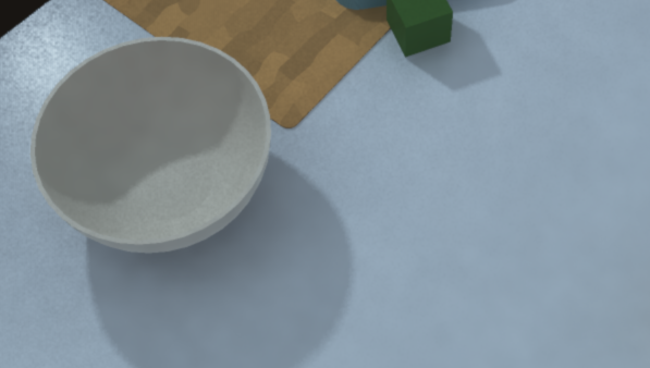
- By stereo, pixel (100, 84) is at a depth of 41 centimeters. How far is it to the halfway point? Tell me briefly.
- That would be 20.5 centimeters.
